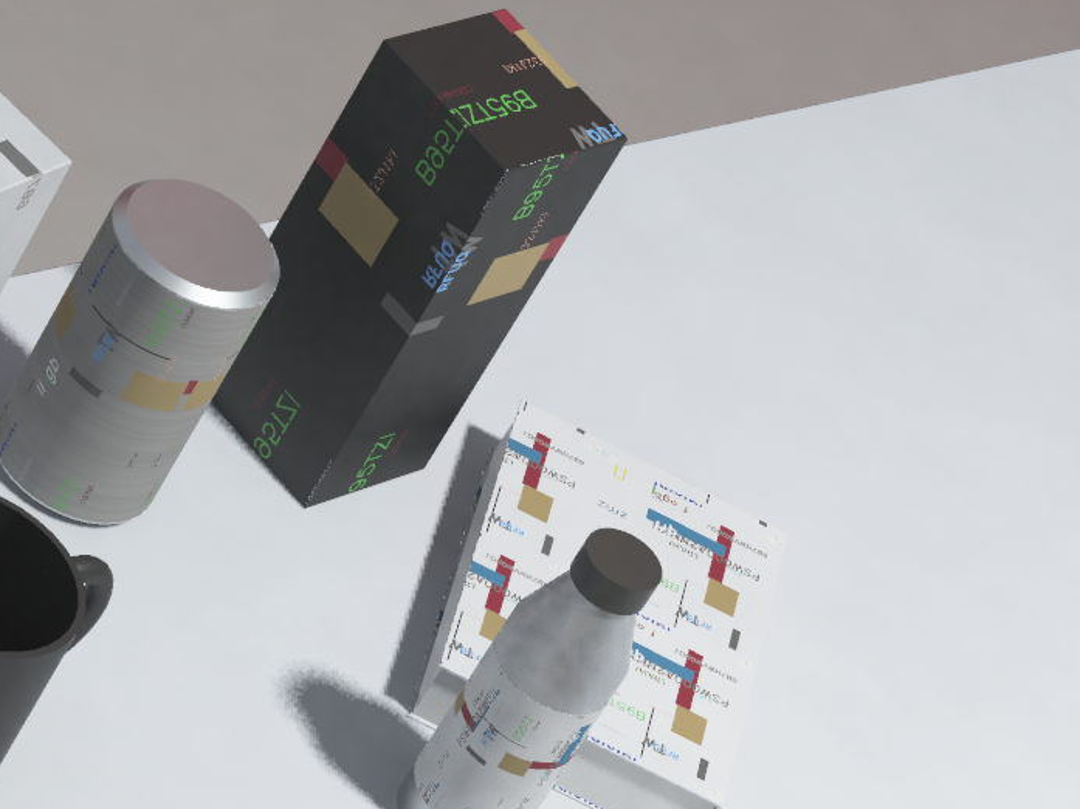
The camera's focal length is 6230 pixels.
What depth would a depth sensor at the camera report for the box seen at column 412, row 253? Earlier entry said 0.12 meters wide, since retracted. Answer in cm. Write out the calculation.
True span ≈ 9.8 cm
Edges: (297, 191), (511, 324)
Span in the image = √((511 − 297)² + (324 − 191)²) = 252 px
Distance from the camera = focal length × true span / span in the image = 6230 × 9.8 / 252 = 242.3 cm
